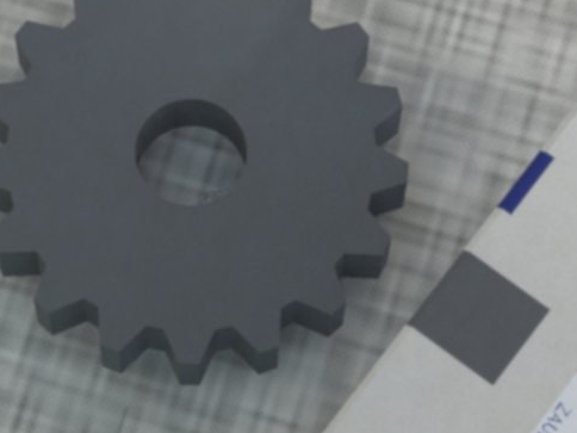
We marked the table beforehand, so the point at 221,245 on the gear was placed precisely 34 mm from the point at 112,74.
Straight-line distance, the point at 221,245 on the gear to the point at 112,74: 34 mm.
